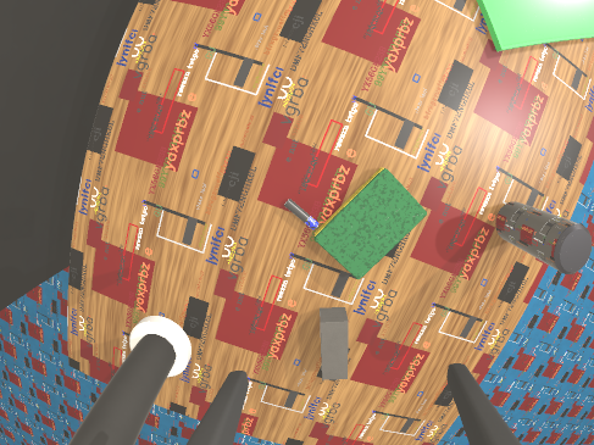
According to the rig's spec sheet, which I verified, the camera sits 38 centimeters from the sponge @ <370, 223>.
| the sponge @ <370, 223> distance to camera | 38 centimeters |
